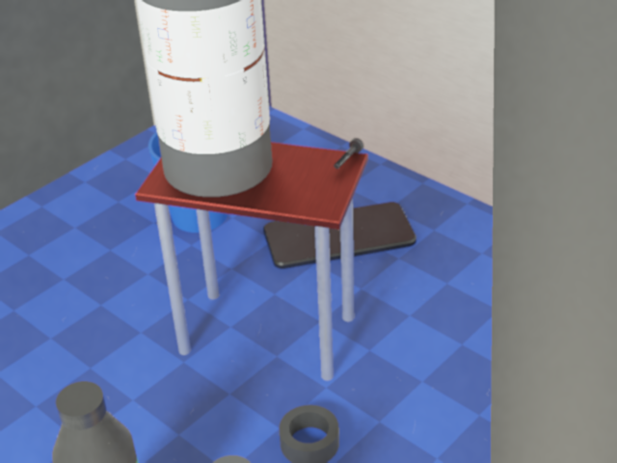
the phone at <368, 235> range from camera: 99 centimetres.
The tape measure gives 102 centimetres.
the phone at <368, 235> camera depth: 102 centimetres.
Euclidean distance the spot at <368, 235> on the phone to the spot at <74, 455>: 45 centimetres.
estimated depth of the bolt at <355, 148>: 82 centimetres.
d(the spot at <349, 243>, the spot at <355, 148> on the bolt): 10 centimetres.
